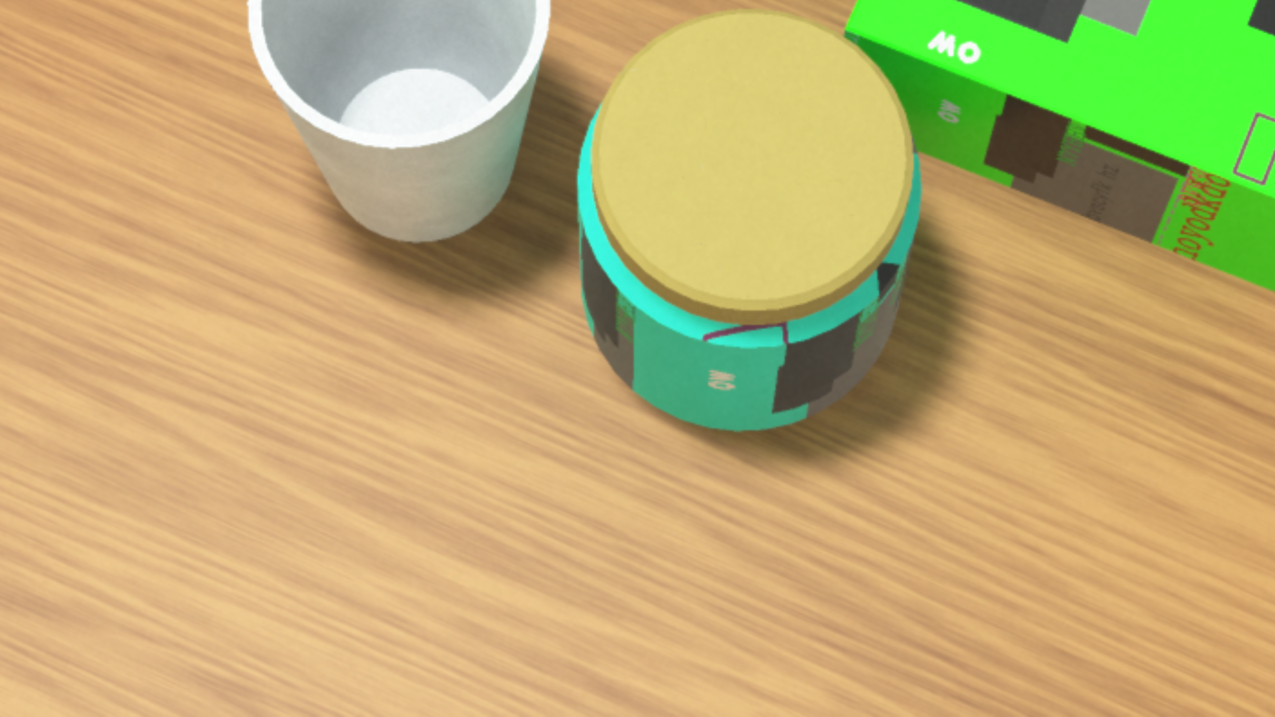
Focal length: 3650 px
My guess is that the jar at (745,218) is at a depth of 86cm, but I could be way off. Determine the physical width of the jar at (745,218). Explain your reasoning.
Distance from the camera ≈ 87.8 cm
Edges: (580, 219), (918, 219)
Span in pixels = 918 - 580 = 338 px
Real span = distance from the camera · span in pixels / focal length = 87.8 · 338 / 3650 = 8.1 cm
